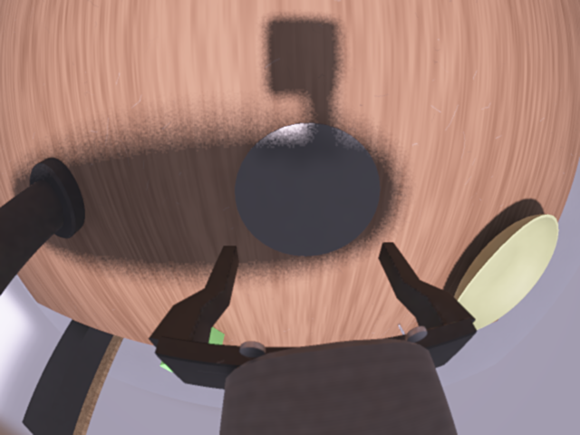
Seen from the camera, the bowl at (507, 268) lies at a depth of 21 cm.
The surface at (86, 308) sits 27 cm from the camera.
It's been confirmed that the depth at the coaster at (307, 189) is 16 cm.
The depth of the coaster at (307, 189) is 16 cm.
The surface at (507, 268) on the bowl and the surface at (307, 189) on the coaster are 31 cm apart.
